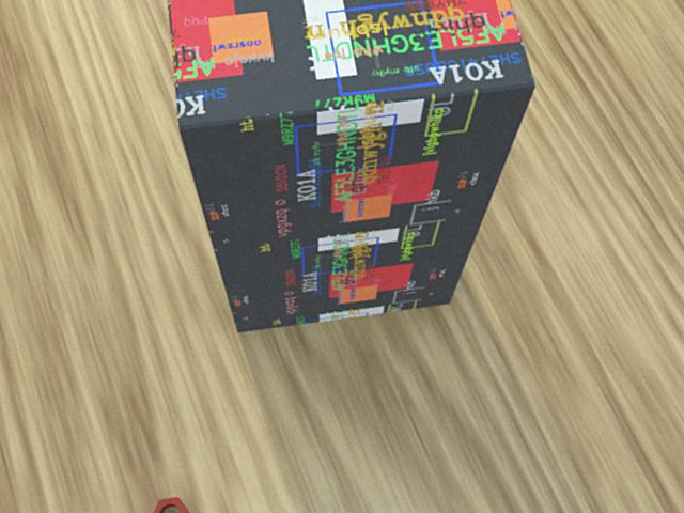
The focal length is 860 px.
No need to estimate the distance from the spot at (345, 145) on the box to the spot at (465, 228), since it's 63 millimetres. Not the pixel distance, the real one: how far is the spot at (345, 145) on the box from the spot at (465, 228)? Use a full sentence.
Between the spot at (345, 145) on the box and the spot at (465, 228), the distance is 63 millimetres.
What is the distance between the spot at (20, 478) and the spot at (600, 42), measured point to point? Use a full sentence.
From the spot at (20, 478) to the spot at (600, 42) it is 265 millimetres.
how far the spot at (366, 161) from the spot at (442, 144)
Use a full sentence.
The vector from the spot at (366, 161) to the spot at (442, 144) has a length of 18 millimetres.
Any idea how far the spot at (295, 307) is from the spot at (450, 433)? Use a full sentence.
Measured in 3D, the distance from the spot at (295, 307) to the spot at (450, 433) is 65 millimetres.
